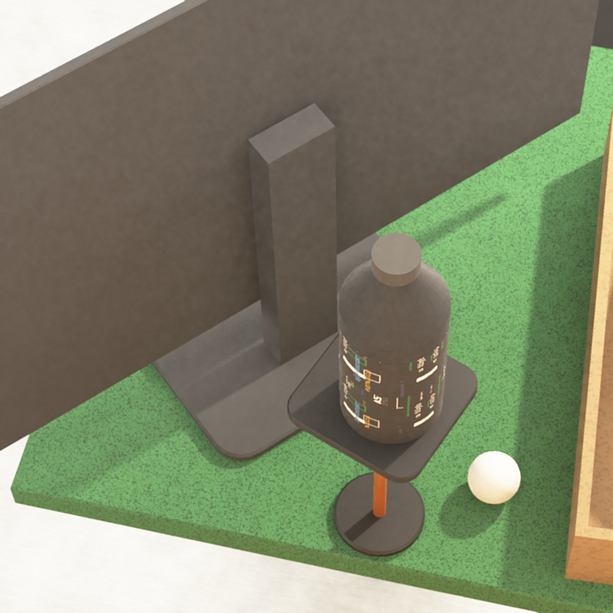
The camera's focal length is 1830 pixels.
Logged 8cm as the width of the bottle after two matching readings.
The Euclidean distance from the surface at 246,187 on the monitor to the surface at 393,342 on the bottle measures 27cm.
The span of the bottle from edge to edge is 8cm.
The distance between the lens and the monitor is 152cm.
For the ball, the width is 5cm.
